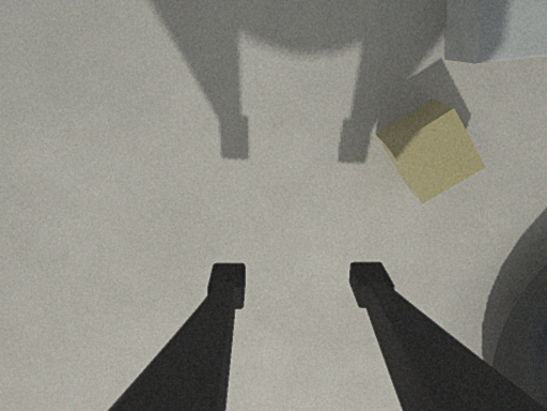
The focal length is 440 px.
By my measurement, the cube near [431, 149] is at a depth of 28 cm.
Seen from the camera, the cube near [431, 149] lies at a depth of 28 cm.
